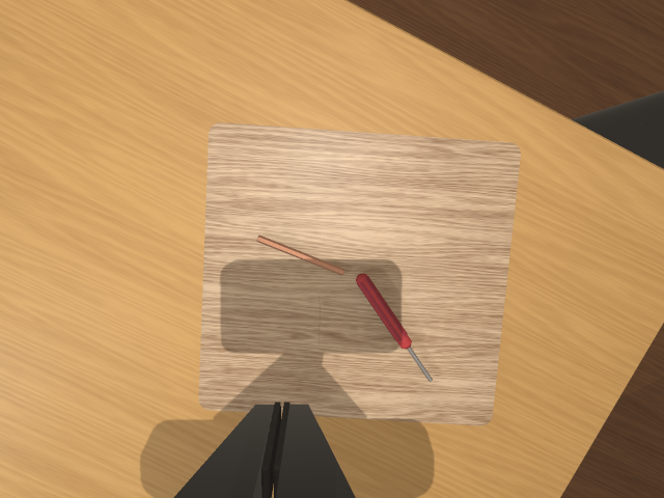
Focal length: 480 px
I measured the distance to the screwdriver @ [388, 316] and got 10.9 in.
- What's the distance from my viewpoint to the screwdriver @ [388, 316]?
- 10.9 in.
